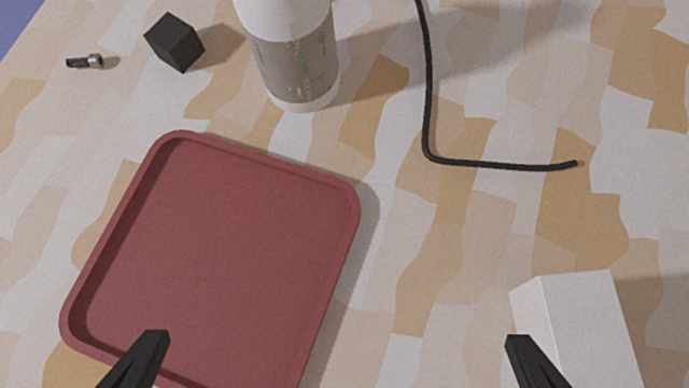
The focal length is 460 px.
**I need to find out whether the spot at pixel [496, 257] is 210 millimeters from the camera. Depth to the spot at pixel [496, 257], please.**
312 millimeters.

